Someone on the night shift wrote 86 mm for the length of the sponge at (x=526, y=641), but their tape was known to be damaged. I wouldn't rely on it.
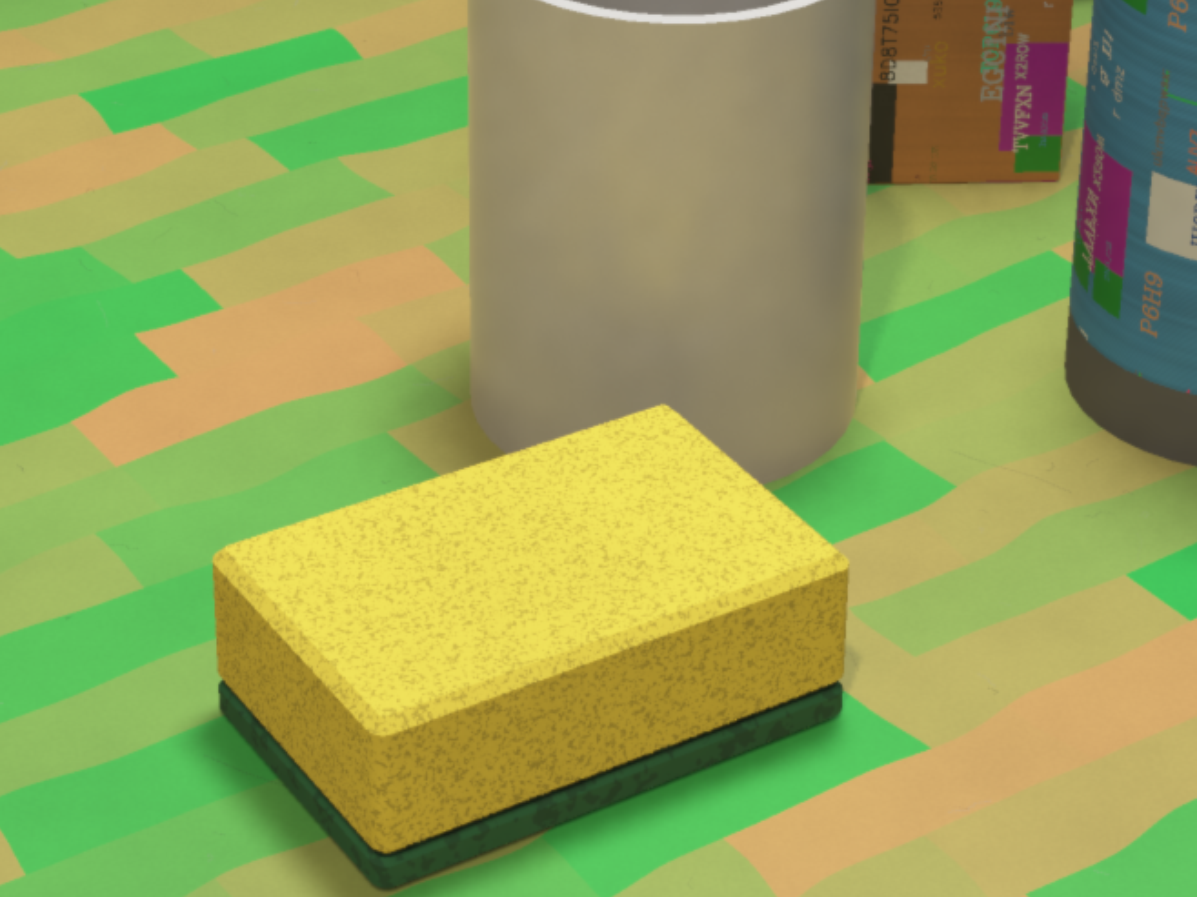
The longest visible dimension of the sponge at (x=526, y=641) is 97 mm.
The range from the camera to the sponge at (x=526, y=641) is 566 mm.
